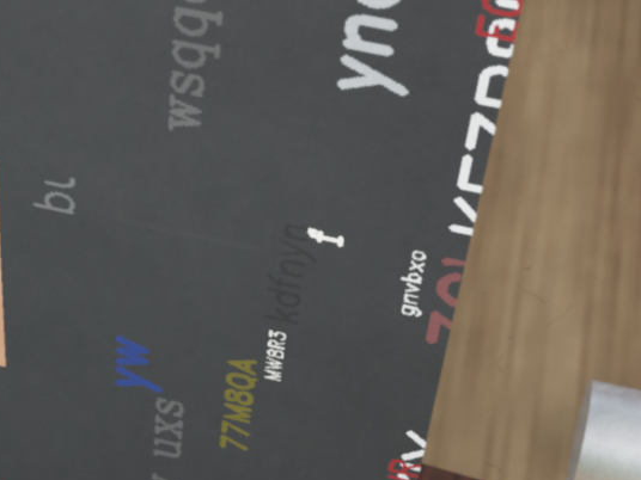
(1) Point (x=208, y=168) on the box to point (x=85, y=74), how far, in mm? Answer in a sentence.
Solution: That's roughly 26 mm.
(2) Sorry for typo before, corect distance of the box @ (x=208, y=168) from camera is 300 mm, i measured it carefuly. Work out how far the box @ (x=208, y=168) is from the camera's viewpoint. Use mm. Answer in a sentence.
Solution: It's 300 mm, as stated.
